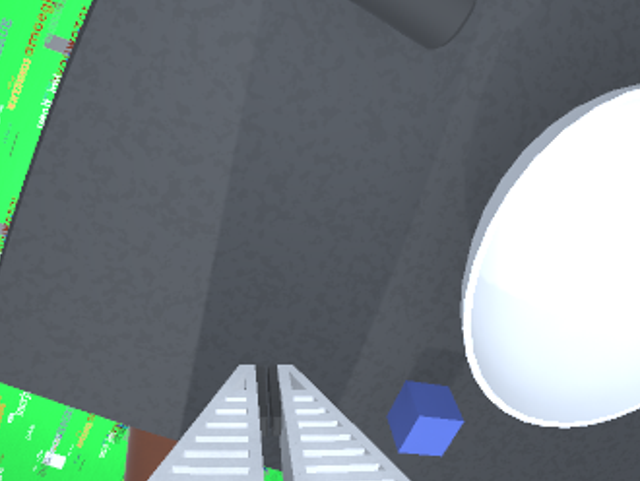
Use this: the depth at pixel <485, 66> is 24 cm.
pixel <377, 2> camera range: 18.6 cm
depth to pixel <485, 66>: 24 cm
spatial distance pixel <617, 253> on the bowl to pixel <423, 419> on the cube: 13.2 cm
